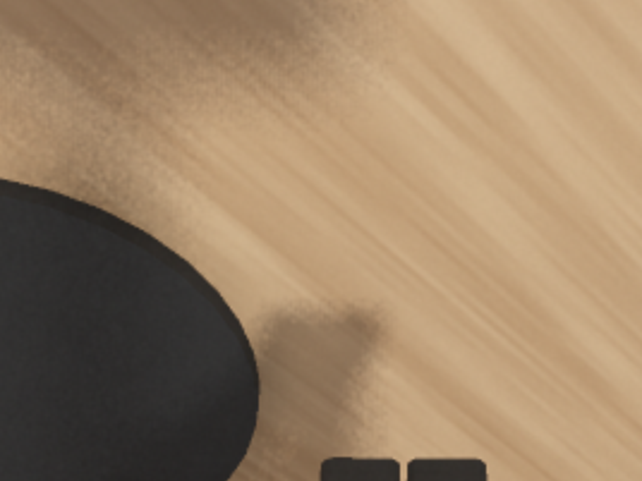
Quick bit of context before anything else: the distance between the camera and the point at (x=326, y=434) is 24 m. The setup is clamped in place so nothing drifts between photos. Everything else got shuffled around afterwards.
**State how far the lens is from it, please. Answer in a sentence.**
About 23.5 centimeters, going by the photo. Is 24 m a typo?

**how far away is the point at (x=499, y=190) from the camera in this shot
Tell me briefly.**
About 18.7 centimeters from the camera.

